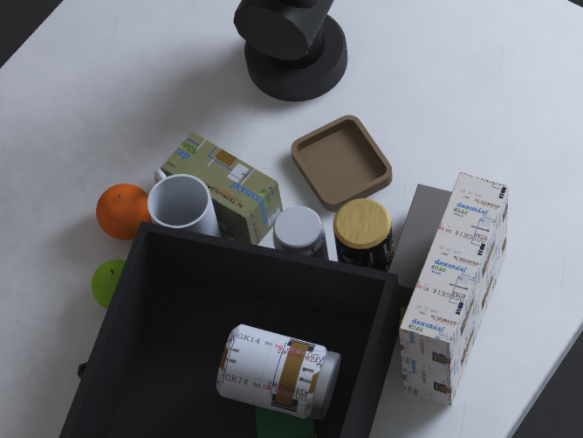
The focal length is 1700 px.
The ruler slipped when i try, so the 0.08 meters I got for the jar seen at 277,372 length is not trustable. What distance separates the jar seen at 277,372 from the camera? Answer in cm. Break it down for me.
Real size ≈ 12.6 cm
Opposite edges: (221, 357), (333, 387)
Size in pixels = √((333 − 221)² + (387 − 357)²) = 116 px
Distance = focal length × real size / size in pixels = 1700 × 12.6 / 116 = 184.7 cm
